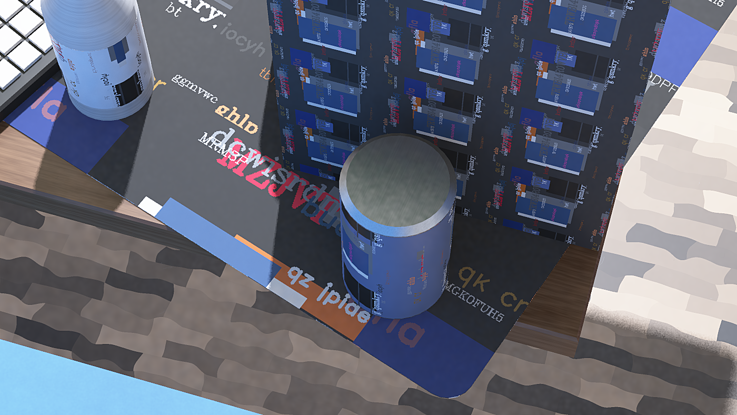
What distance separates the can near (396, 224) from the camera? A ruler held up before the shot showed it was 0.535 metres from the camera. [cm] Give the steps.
Depth ≈ 53.5 cm, as given
Answer: 53.5 cm
